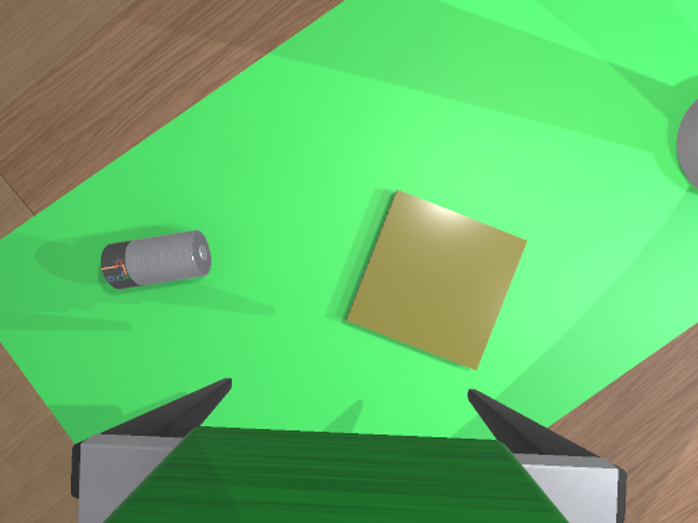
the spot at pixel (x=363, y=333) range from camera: 0.269 meters
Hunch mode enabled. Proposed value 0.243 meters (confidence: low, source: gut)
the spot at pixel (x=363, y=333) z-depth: 0.269 meters
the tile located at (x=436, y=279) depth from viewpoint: 0.26 meters
